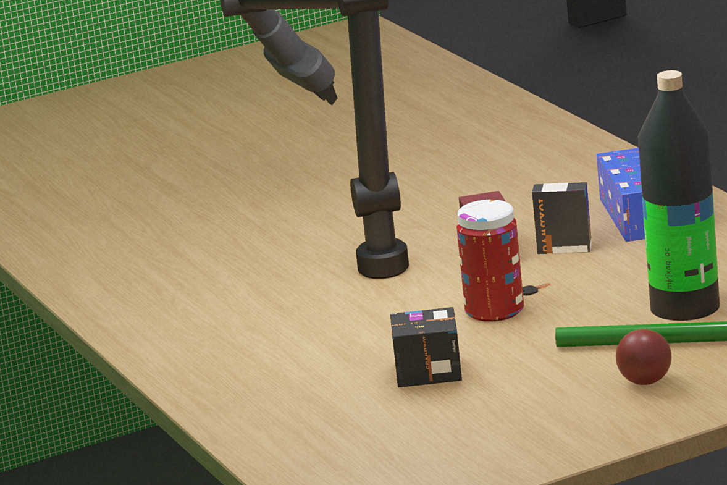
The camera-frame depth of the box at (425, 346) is 3.49 m.
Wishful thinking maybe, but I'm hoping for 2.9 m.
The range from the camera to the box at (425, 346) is 3.49 m.
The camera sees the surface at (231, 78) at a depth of 4.68 m.
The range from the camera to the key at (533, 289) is 3.74 m.
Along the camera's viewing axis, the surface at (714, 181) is 5.77 m out.
